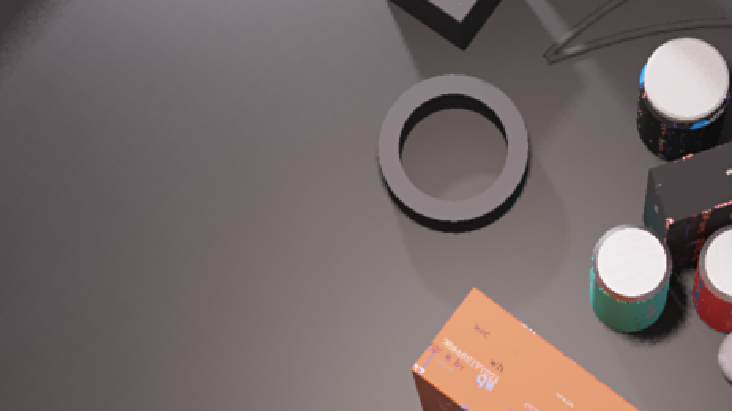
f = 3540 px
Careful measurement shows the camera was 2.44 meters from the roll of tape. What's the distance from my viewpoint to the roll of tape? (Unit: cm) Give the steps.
Depth = 244.0 cm, as given
There's nothing to calculate: the depth is 244.0 cm.
